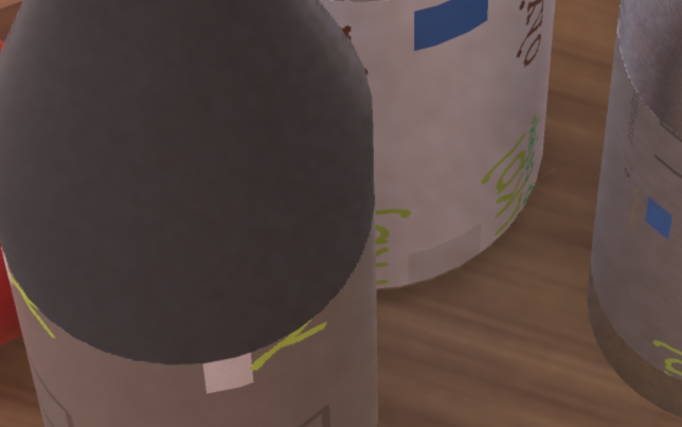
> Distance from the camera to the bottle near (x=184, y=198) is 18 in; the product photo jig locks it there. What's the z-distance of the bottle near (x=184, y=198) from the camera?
18 in
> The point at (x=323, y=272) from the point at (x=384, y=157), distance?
4.4 in
